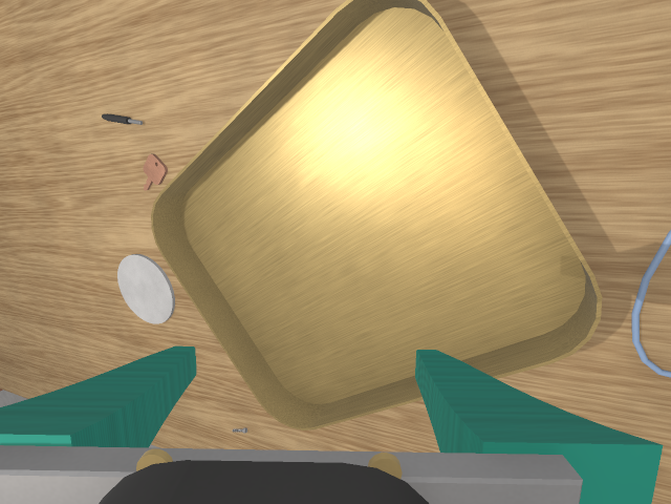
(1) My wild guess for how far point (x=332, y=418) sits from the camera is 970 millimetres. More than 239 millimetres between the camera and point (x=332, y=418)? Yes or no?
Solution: yes
